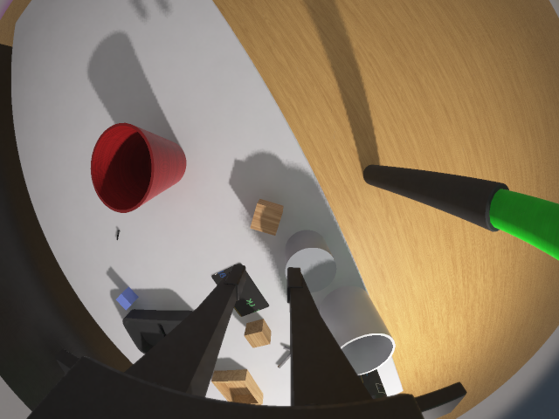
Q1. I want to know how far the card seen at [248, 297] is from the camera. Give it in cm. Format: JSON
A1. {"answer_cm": 32.3}

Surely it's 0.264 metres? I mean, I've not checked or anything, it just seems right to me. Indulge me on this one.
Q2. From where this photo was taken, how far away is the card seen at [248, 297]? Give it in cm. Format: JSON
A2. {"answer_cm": 32.3}

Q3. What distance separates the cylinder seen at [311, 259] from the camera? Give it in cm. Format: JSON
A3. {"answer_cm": 24.1}

